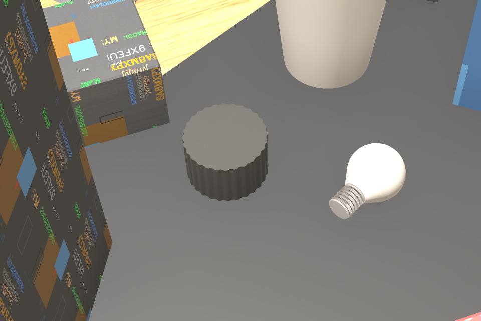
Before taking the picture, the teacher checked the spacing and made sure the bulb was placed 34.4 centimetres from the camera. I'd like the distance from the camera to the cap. Depth: 35.3 centimetres.
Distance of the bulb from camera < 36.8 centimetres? yes
